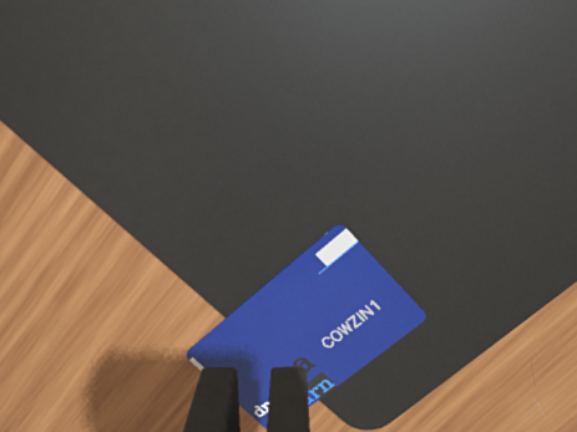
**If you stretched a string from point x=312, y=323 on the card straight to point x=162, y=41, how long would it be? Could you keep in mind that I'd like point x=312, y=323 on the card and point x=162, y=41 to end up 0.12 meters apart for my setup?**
0.119 meters.

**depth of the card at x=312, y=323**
0.177 meters.

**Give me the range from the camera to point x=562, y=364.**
0.182 meters.

